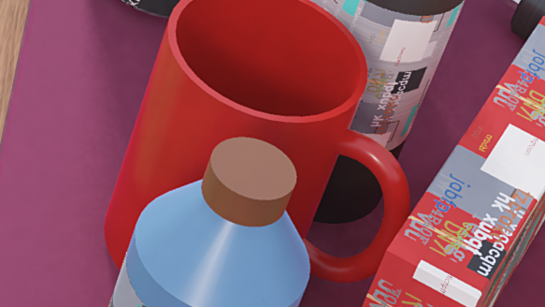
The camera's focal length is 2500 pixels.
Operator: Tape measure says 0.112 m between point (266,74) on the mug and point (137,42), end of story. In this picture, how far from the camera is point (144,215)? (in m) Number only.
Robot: 0.864
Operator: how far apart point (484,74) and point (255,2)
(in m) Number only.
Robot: 0.199
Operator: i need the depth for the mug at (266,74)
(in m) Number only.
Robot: 0.983
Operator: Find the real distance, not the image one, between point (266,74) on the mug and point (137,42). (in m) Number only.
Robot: 0.112
